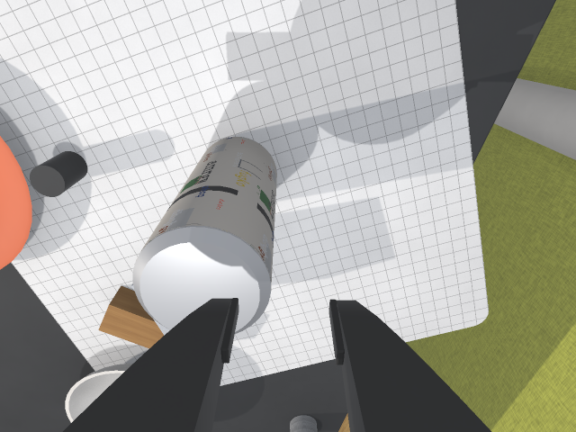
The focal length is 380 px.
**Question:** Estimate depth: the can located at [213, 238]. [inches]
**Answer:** 5.2 inches

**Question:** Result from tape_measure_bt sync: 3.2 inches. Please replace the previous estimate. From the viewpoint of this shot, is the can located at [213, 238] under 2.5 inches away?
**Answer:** No

